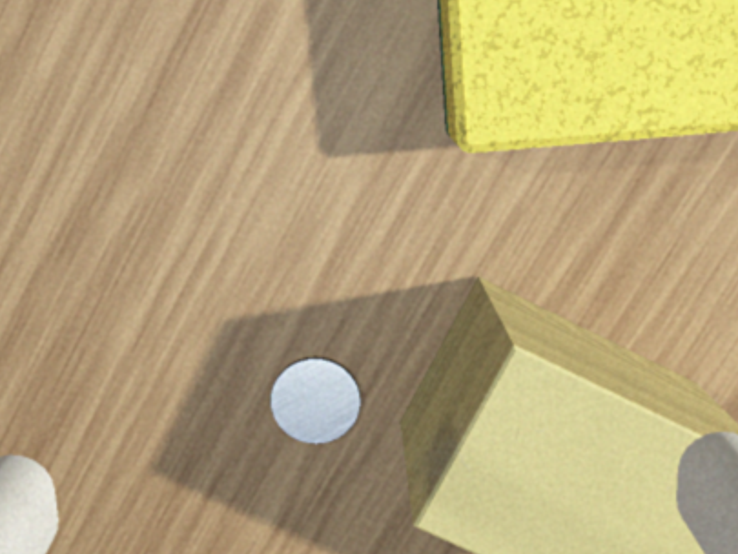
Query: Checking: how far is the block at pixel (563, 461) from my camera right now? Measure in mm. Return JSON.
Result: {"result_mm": 190}
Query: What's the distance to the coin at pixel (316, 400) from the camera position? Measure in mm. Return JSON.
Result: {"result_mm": 242}
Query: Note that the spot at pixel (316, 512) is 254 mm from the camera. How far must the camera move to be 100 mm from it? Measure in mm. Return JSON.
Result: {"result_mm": 154}
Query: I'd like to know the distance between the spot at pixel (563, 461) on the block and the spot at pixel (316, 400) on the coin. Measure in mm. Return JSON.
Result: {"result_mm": 73}
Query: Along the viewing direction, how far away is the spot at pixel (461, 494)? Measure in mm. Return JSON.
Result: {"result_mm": 194}
